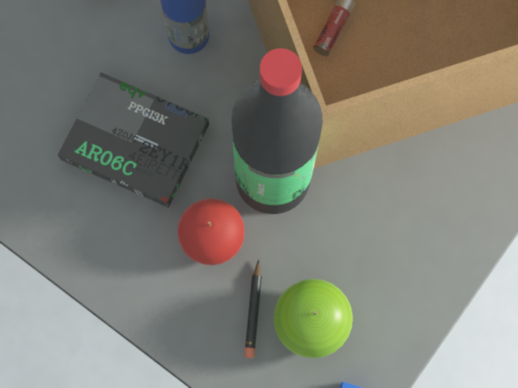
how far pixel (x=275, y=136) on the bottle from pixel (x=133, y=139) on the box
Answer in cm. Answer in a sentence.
Between pixel (x=275, y=136) on the bottle and pixel (x=133, y=139) on the box, the distance is 24.7 centimetres.
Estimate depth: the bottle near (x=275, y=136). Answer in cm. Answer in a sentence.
The bottle near (x=275, y=136) sits 77 centimetres from the camera.
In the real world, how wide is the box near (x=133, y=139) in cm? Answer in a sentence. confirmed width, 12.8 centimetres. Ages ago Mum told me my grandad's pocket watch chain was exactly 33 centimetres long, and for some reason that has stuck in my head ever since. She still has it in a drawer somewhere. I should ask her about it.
The span of the box near (x=133, y=139) from edge to edge is 12.8 centimetres.
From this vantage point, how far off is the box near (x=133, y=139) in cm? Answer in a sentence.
The box near (x=133, y=139) is at a depth of 100.9 centimetres.
